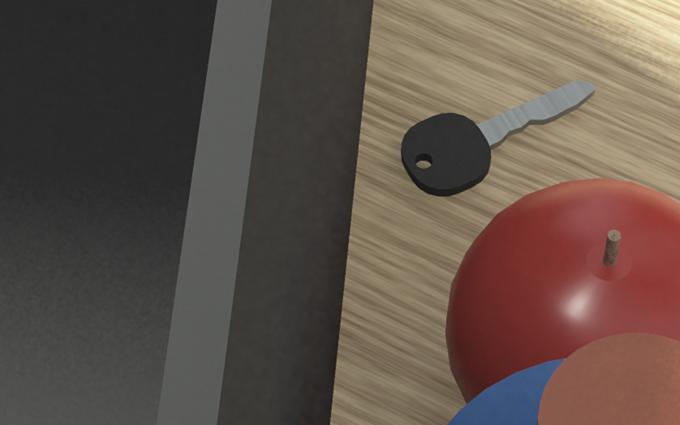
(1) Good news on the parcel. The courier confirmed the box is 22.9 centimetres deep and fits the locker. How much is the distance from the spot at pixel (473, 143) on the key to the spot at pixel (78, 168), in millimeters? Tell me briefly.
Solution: Roughly 90 millimetres in a straight line.
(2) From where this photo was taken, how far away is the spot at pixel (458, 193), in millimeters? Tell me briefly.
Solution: Roughly 524 millimetres from the viewpoint.
